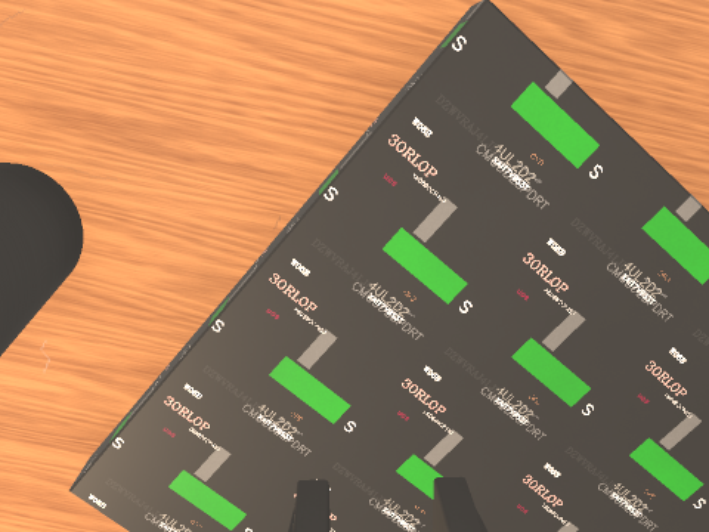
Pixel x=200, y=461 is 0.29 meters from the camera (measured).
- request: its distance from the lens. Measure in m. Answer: 0.29
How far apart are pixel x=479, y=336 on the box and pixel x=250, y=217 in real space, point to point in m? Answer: 0.115
